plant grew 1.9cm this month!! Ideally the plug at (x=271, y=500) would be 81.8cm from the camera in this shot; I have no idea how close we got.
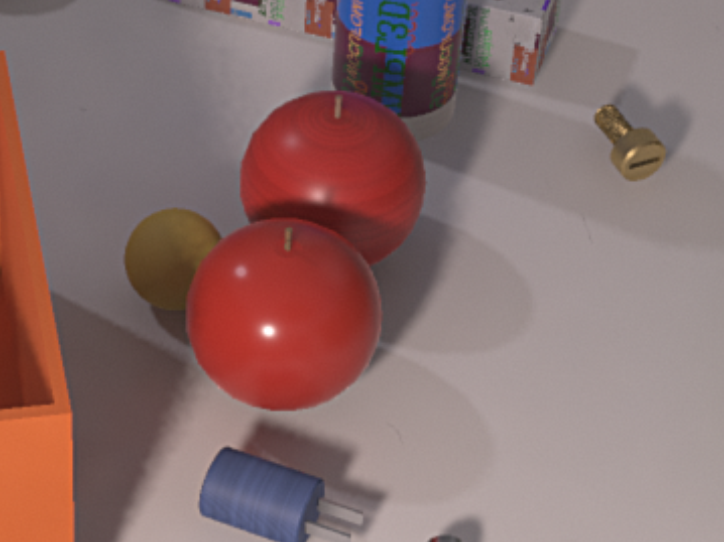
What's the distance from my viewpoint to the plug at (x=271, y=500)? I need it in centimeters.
Estimated at 99.5 centimeters.

